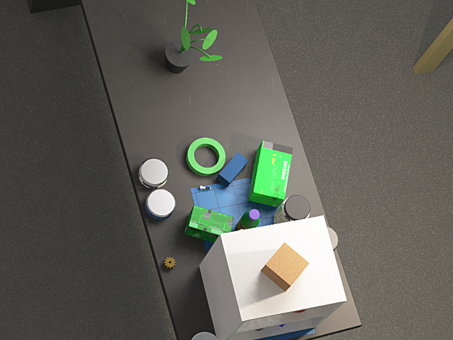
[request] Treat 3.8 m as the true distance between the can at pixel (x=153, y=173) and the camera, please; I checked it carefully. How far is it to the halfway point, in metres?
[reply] 1.9
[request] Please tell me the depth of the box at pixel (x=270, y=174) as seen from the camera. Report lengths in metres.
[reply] 3.8
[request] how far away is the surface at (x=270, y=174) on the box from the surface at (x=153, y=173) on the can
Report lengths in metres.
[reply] 0.3
